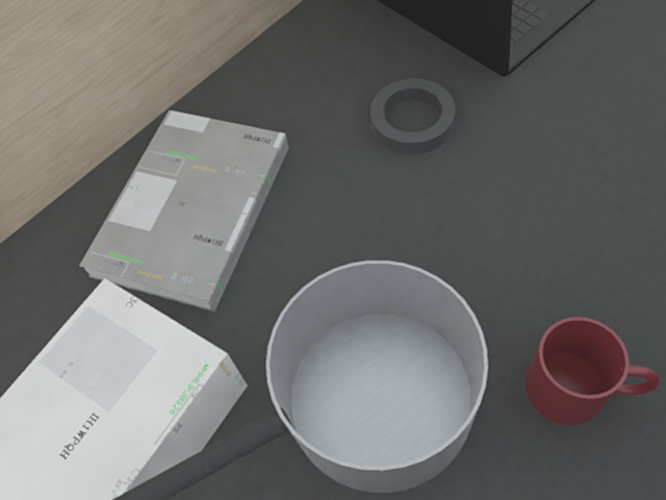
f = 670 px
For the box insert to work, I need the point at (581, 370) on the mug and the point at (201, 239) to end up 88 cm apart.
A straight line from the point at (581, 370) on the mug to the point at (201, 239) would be 45 cm long.
